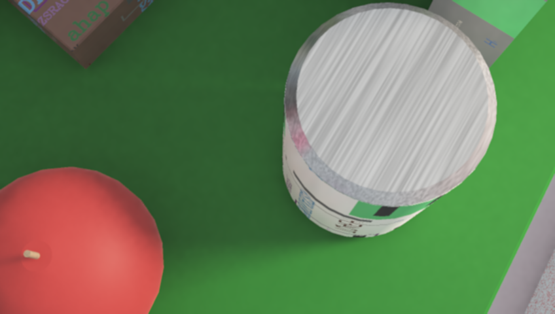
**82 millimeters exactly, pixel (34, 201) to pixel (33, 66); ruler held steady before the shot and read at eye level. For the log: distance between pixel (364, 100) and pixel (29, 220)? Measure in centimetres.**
It comes to 9.9 cm.

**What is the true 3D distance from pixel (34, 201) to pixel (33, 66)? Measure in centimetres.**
Using the given value, 8.2 cm.

